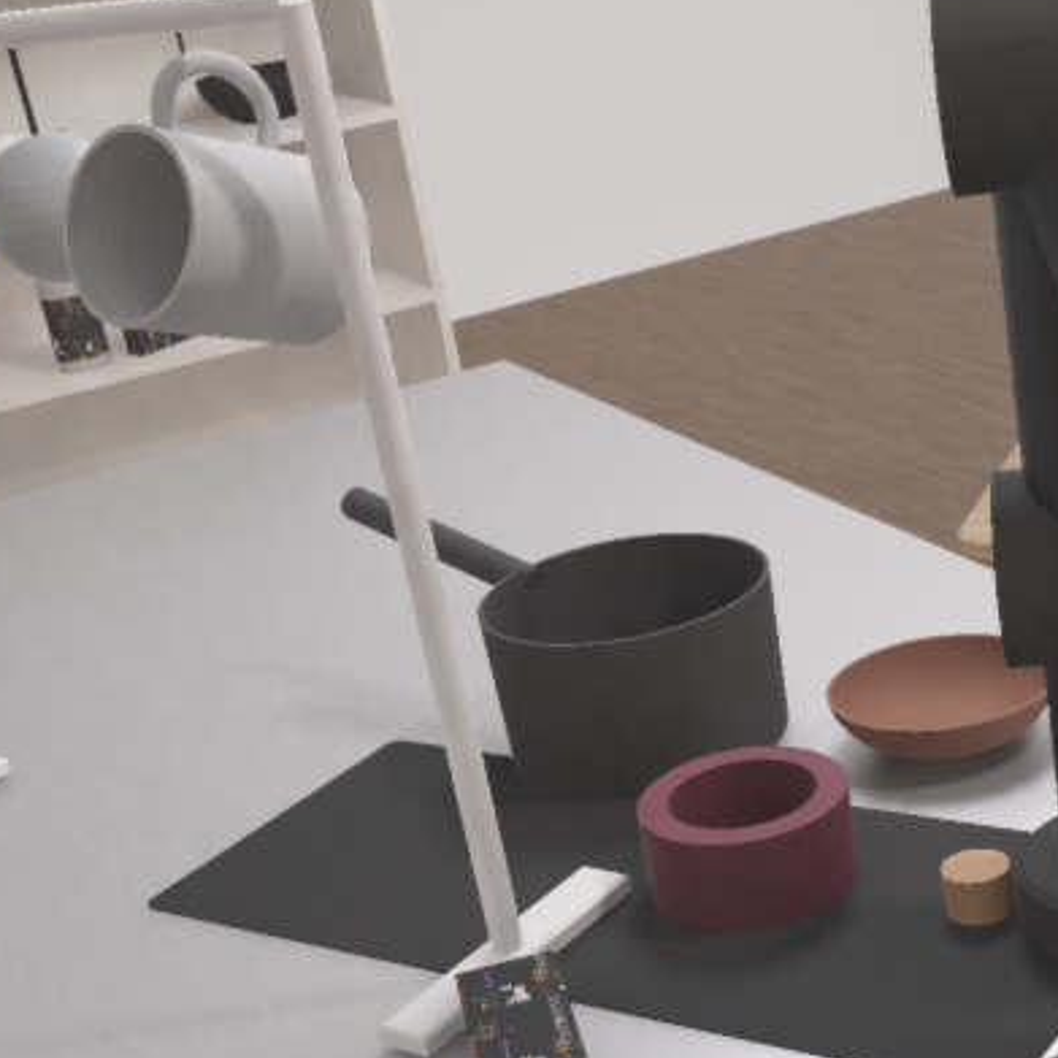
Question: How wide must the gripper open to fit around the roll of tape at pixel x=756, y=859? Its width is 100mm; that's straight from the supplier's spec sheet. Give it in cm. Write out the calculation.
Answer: Physical span ≈ 10.0 cm (given)
There's nothing to calculate: the width is 10.0 cm.
